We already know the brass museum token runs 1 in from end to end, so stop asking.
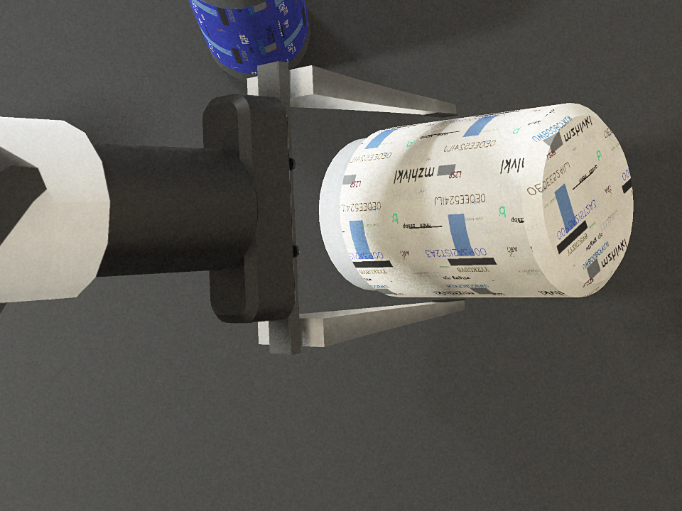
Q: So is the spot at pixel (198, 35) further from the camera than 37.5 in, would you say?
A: no
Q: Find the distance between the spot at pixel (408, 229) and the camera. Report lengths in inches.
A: 19.9 in
